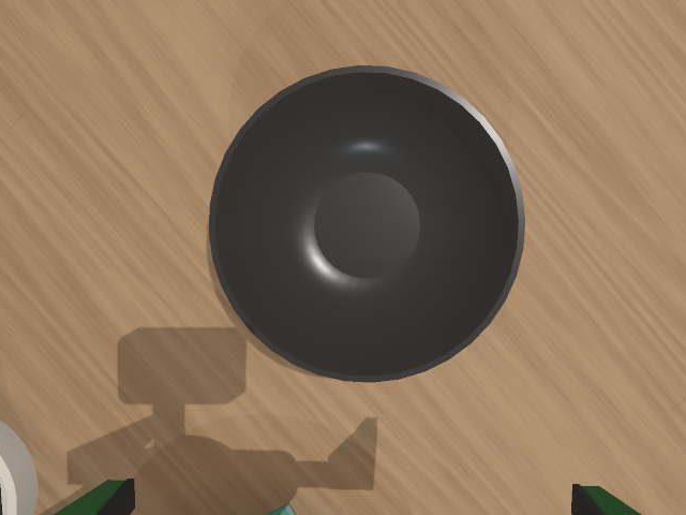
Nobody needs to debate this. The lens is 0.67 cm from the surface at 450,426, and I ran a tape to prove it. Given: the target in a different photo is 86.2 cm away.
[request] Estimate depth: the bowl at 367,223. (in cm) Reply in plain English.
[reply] The bowl at 367,223 sits about 30 cm away.
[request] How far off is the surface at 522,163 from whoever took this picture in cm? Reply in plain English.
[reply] That's 29.8 cm.
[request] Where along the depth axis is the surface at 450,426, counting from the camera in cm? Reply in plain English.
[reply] It looks closer to 30.9 cm, so I'd double-check that 0.67 cm.
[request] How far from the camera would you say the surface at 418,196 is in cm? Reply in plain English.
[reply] Roughly 29.7 cm.
